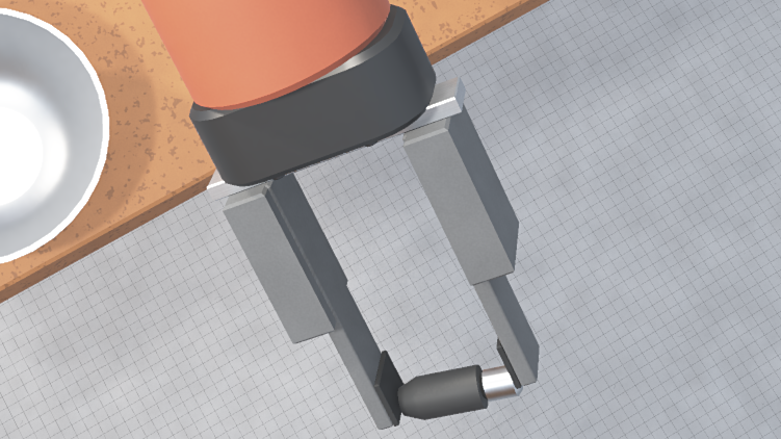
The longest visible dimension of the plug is 1.6 inches.
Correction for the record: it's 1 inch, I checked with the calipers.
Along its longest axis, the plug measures 1 inch.
